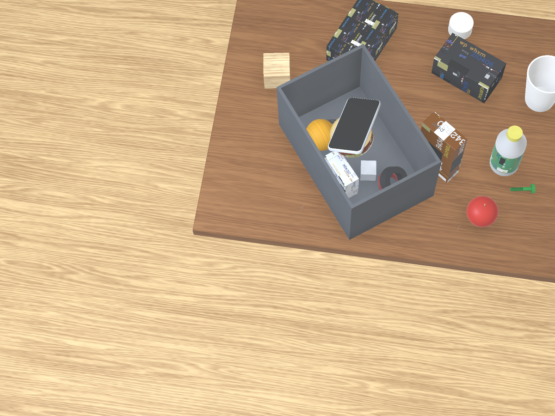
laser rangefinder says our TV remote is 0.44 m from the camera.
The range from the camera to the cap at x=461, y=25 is 2.56 m.
